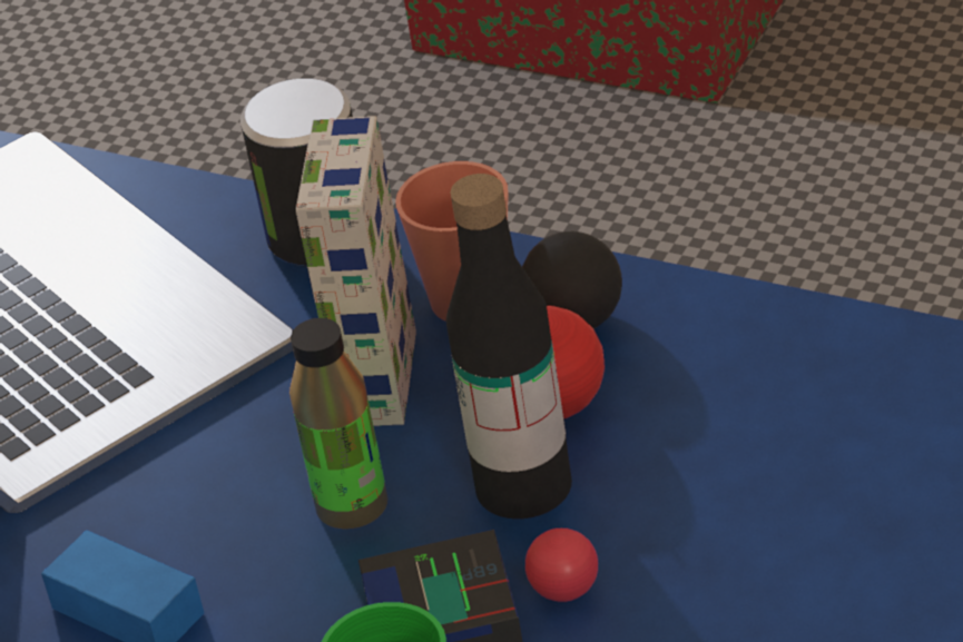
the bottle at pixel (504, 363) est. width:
0.06 metres
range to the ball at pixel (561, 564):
1.69 metres
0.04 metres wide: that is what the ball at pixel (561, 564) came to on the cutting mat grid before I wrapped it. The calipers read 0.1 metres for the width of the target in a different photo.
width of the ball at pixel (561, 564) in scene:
0.04 metres
